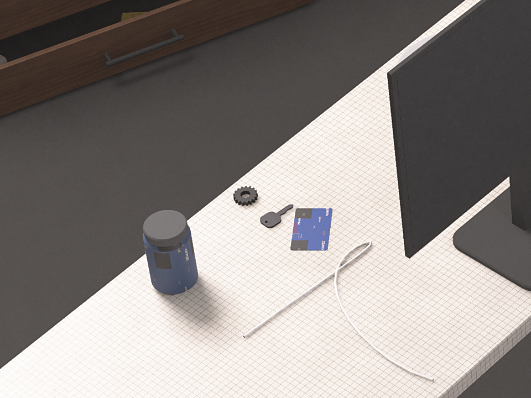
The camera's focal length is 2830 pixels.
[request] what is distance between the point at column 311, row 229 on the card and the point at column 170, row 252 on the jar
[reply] 0.24 meters
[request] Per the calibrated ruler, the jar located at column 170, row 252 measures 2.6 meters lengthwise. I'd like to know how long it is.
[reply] About 0.12 meters, going by the photo. Is 2.6 meters a typo?
